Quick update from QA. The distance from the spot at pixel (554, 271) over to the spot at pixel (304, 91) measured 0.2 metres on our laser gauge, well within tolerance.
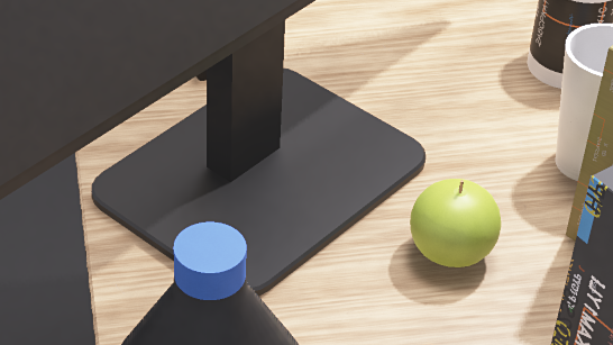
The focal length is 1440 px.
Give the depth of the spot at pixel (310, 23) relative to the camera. Roughly 0.97 metres
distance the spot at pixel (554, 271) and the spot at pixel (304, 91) 0.2 metres
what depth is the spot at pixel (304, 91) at Roughly 0.91 metres
